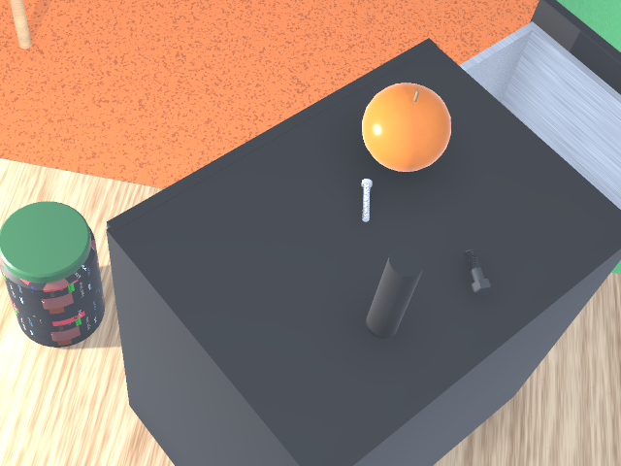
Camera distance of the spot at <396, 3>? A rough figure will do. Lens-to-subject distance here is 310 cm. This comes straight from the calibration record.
310 cm

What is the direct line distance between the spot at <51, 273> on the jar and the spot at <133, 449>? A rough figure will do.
26 cm

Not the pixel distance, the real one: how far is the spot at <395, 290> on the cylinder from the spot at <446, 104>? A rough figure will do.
31 cm

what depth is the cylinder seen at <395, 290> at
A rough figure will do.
74 cm

